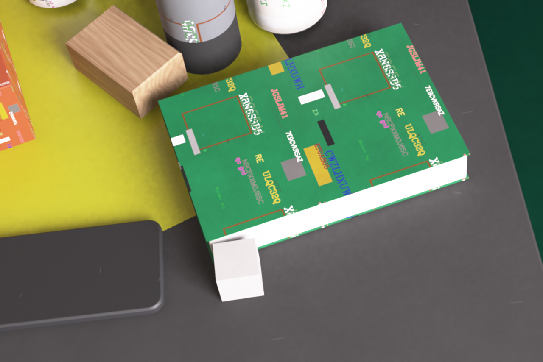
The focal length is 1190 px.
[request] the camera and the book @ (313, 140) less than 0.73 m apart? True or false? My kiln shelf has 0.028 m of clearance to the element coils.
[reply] False.
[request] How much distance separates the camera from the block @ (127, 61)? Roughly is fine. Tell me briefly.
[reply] It's roughly 0.94 m from the lens.
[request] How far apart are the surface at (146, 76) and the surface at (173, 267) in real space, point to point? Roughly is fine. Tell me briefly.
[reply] Straight line: 0.16 m.
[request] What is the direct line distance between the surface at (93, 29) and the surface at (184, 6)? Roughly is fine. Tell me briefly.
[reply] Around 0.1 m, point to point.
